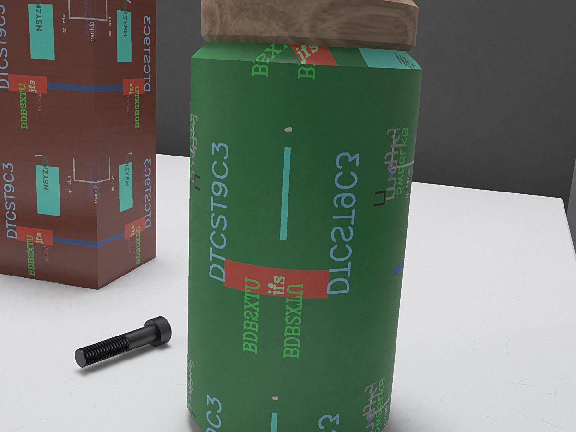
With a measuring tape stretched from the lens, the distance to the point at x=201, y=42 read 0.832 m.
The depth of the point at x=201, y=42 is 0.832 m.
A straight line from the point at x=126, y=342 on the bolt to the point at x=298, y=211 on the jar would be 0.126 m long.
